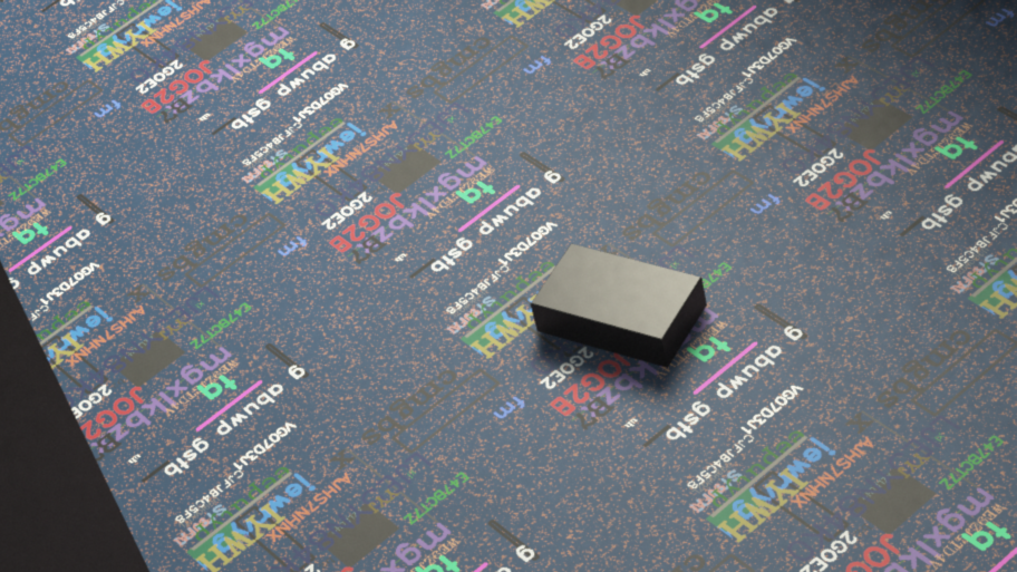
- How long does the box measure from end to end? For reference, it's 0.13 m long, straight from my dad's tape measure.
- 0.13 m.
